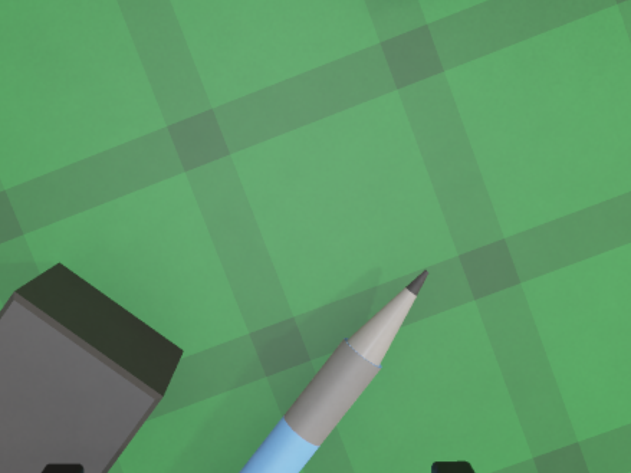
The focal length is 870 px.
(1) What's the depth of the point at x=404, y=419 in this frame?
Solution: I'd say 17.1 cm.
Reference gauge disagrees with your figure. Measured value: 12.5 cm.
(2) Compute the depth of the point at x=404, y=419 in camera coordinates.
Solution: From what you told me, 12.5 cm.
